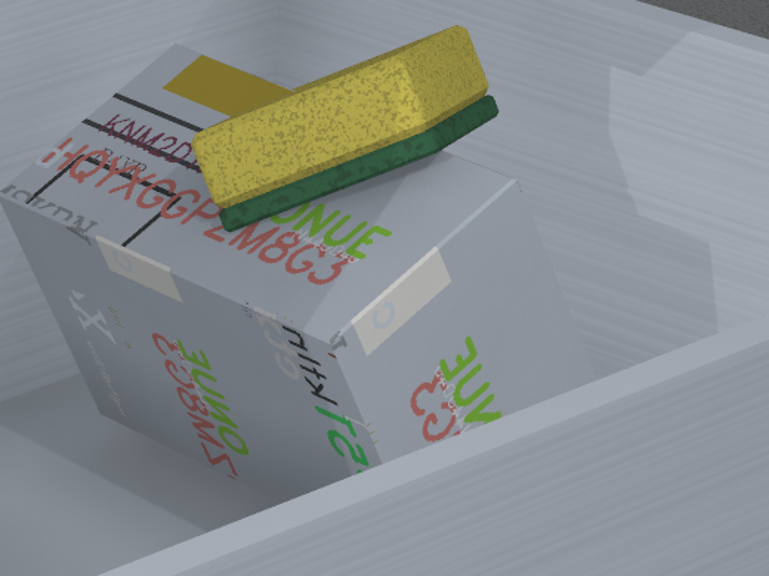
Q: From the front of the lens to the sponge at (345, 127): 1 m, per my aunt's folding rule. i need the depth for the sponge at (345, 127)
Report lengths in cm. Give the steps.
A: Depth = 100.0 cm, as given
So the depth is 100.0 cm.
